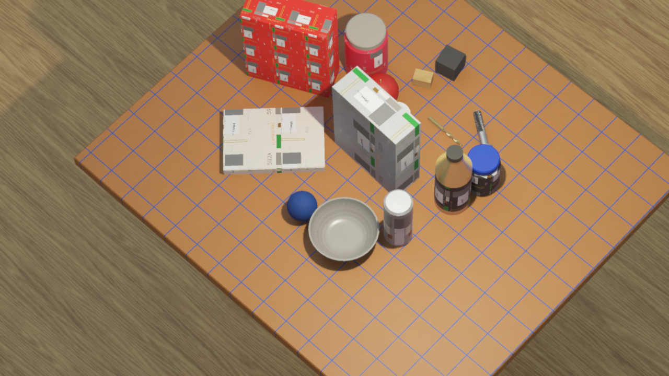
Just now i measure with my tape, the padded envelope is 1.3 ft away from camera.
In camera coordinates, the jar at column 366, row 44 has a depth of 12.5 ft.
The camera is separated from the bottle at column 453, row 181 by 12.1 ft.
